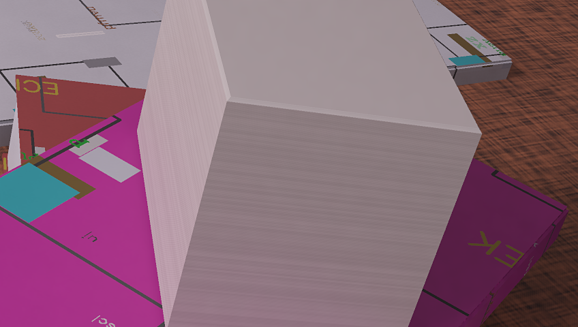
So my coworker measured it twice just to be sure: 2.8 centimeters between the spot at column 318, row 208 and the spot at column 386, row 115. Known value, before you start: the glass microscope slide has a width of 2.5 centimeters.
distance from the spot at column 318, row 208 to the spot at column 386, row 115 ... 2.8 centimeters.
